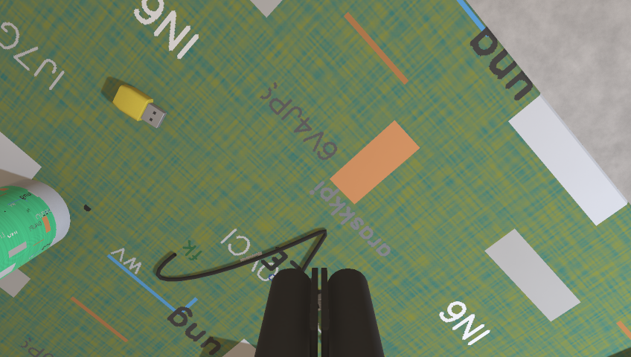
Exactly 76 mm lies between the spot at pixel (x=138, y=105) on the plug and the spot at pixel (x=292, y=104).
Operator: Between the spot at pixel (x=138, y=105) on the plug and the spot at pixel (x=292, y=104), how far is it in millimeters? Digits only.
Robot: 76
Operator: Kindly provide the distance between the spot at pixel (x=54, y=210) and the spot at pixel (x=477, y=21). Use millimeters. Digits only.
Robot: 237
